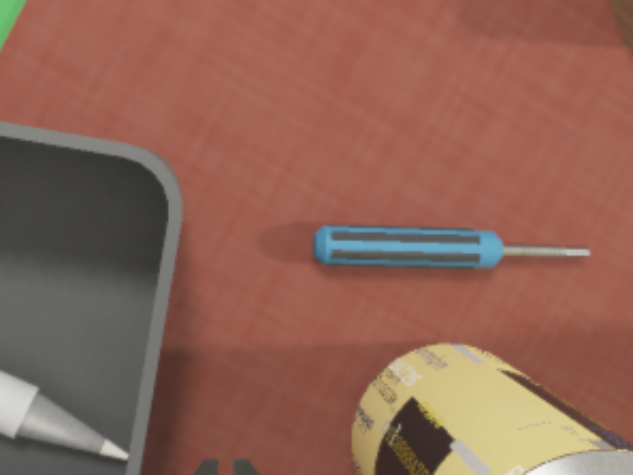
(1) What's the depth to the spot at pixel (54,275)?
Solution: 25.3 centimeters.
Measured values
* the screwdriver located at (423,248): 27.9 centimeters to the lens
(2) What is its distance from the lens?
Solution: 27.9 centimeters.
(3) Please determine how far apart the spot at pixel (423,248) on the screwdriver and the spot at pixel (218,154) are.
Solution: 8.6 centimeters.
